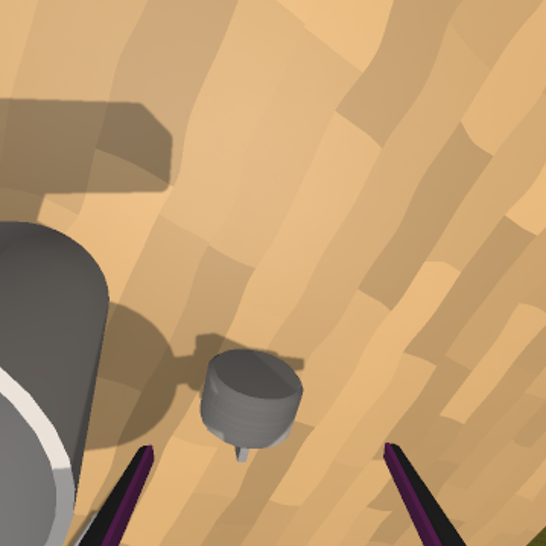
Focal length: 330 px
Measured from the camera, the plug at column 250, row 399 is 4.8 inches away.
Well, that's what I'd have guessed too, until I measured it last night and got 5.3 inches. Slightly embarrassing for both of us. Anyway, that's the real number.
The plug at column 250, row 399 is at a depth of 5.3 inches.
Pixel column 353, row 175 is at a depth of 6.6 inches.
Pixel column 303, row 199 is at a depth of 6.5 inches.
